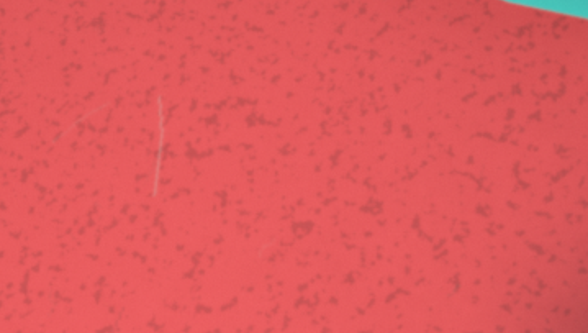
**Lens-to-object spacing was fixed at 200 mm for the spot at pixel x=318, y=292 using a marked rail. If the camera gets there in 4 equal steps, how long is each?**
50 mm.

